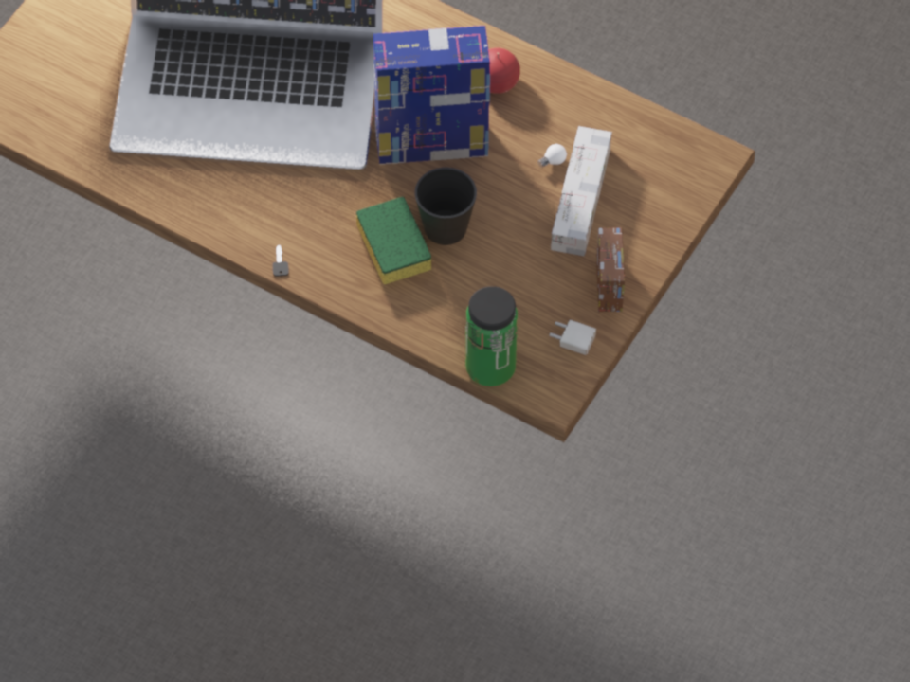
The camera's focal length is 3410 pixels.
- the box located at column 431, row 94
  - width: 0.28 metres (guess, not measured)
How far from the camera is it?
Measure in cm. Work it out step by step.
Real size: about 15.0 cm
Opposite edges: (375, 99), (489, 90)
Size in the image = sqrt((489 - 375)^2 + (99 - 90)^2) = 114 px
Depth = focal length * real size / size in the image = 3410 * 15.0 / 114 = 448.7 cm
